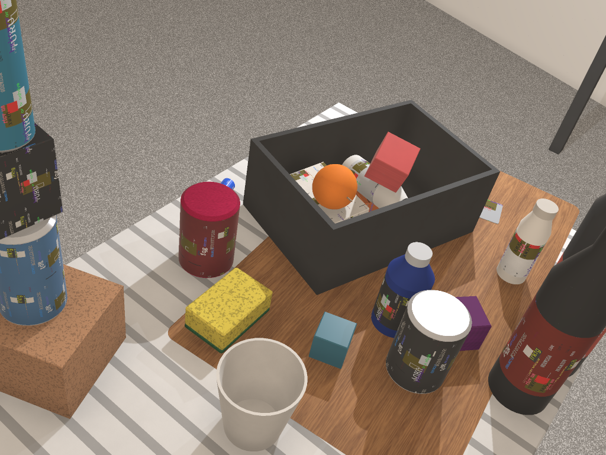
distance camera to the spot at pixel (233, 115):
2794 mm
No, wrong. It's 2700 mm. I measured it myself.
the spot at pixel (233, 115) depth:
2700 mm
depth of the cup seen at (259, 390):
695 mm
